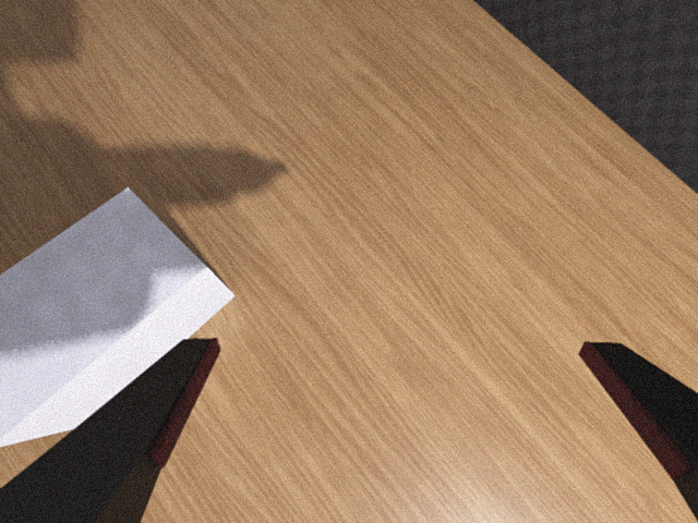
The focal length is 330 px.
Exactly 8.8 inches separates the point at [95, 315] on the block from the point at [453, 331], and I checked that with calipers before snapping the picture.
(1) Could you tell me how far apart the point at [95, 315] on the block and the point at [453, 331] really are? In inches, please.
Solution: 8.8 inches
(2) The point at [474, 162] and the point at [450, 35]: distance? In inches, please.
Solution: 6.2 inches
